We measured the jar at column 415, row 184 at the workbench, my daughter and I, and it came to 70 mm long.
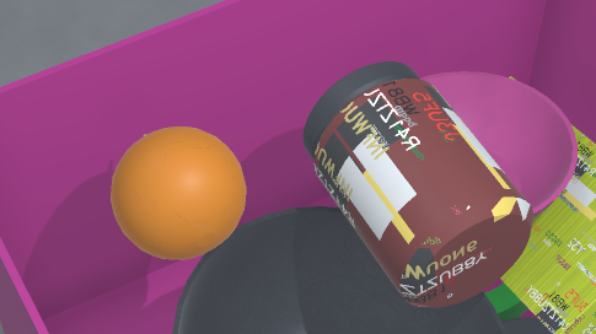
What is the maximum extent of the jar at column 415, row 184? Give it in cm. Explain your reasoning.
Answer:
True size = 7.0 cm (given)
Answer: 7.0 cm
